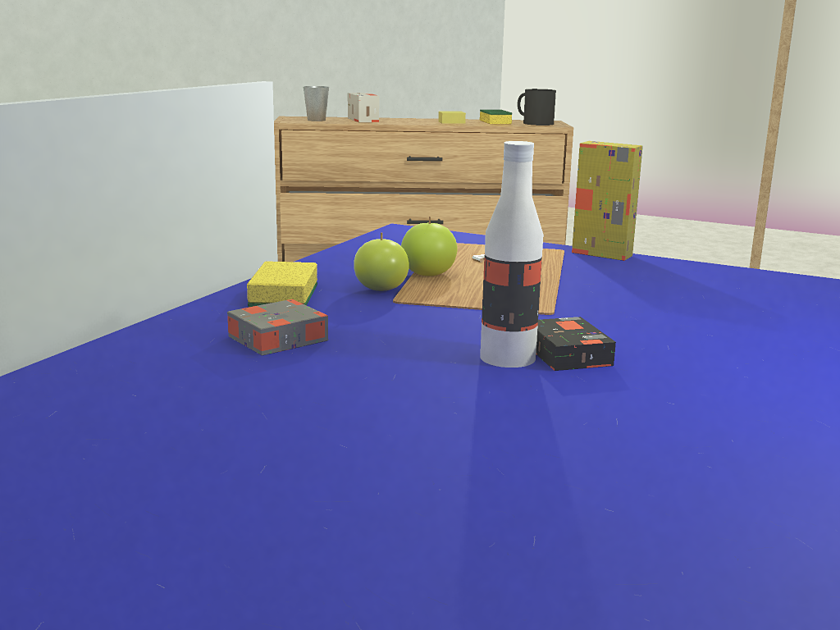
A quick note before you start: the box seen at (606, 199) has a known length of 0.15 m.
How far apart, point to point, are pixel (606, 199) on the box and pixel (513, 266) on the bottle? 0.449 m
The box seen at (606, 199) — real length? 0.15 m
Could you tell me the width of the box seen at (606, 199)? 0.079 m
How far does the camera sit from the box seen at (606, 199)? 1.211 m
